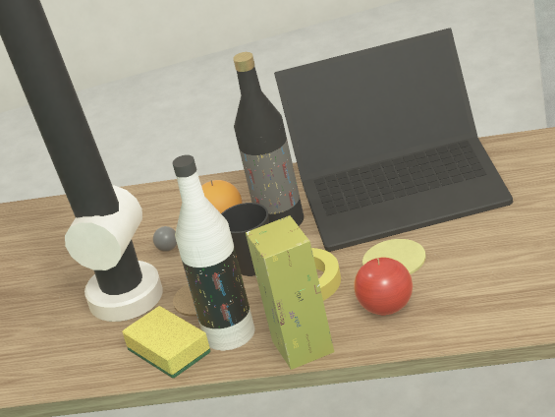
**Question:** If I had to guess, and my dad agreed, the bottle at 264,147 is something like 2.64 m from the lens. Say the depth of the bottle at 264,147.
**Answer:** Depth: 2.26 m.

